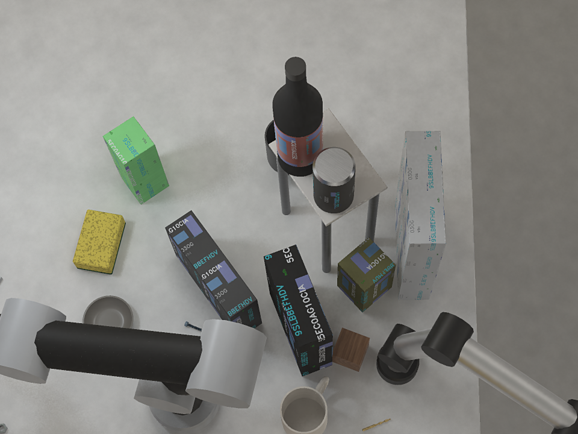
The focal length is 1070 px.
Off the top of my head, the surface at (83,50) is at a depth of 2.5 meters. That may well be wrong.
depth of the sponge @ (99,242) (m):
2
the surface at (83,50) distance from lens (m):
2.2
